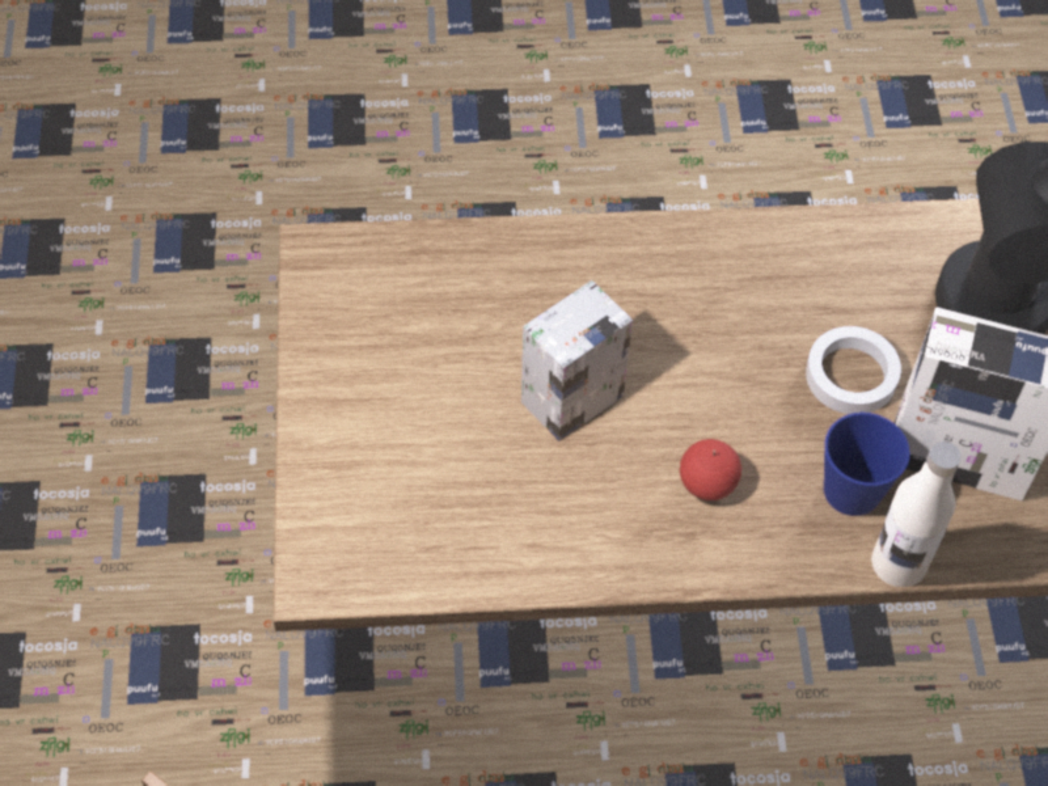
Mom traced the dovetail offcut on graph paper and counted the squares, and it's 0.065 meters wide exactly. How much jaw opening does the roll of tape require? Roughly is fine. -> 0.1 meters.
